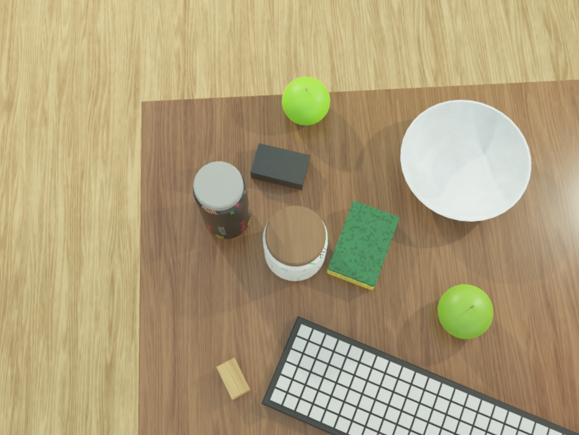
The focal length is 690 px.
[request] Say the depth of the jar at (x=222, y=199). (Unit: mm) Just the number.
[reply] 890
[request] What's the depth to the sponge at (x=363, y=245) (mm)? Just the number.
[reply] 995
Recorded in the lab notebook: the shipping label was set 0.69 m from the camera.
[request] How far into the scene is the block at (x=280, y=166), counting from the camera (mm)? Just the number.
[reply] 1035
